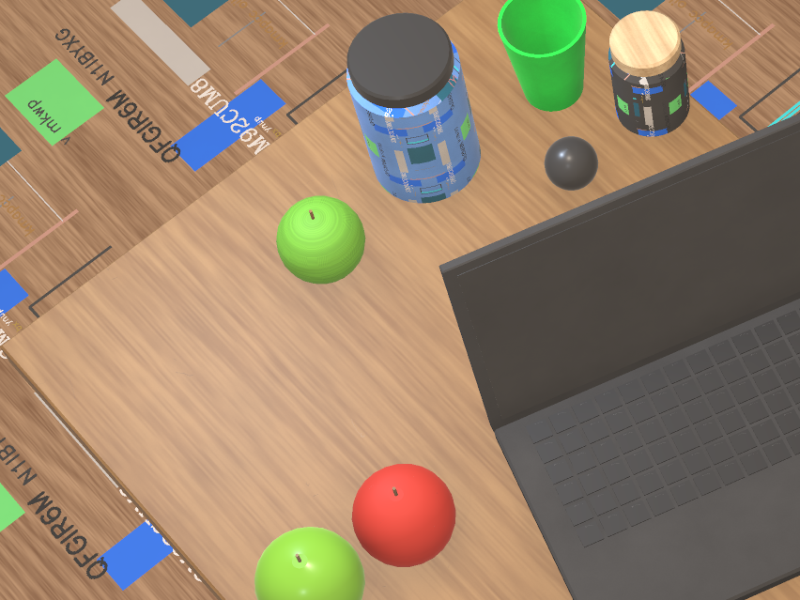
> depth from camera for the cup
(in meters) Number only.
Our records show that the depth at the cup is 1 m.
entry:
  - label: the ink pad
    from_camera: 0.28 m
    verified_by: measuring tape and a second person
1
